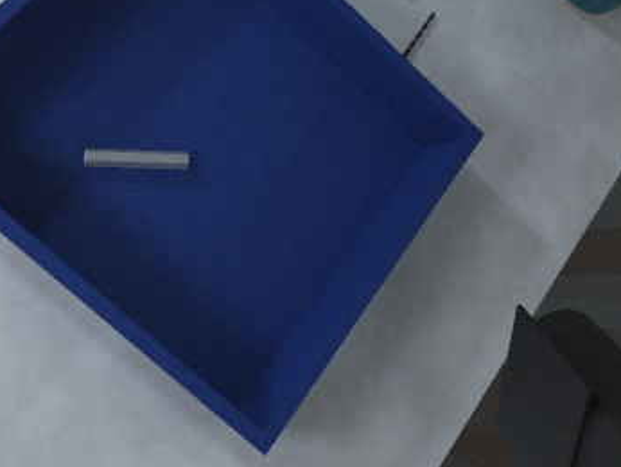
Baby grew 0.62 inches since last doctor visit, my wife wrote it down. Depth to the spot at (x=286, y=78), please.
approx. 13.5 inches
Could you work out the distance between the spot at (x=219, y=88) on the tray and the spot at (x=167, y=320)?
approx. 5.2 inches
